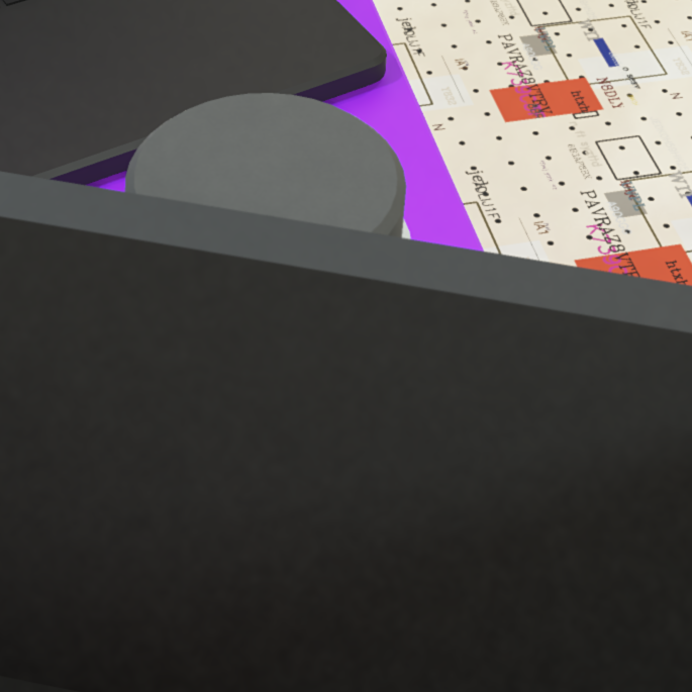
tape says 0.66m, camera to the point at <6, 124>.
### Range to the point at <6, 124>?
You said it's 0.66m.

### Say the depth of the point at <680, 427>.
Depth: 0.336m.

